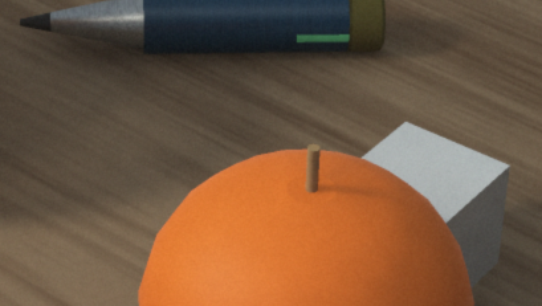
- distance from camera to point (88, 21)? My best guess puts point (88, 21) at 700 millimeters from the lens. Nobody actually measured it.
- roughly 543 millimeters
